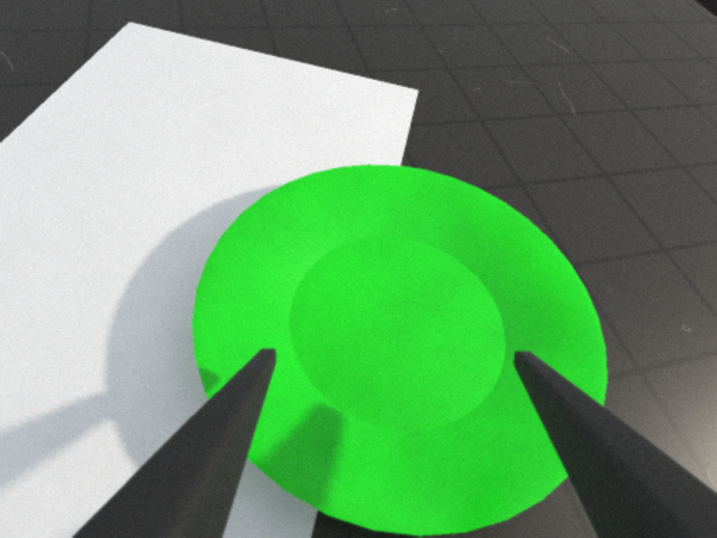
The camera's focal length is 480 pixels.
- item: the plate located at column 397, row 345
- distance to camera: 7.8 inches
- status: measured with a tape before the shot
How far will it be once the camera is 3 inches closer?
4.8 inches
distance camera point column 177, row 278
8.2 inches
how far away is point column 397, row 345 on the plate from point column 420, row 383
0.7 inches
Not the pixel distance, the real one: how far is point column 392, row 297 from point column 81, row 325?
5 inches
